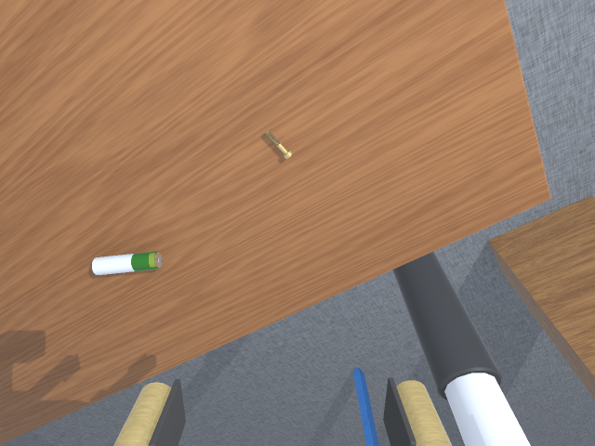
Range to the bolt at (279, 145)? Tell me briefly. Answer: 29.7 cm, roughly.
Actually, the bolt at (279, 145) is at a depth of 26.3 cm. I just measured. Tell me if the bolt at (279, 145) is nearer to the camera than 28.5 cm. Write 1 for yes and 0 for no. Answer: 1
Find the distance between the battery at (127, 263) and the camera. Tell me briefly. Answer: 31.2 cm.
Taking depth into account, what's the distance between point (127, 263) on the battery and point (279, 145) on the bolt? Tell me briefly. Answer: 17.3 cm
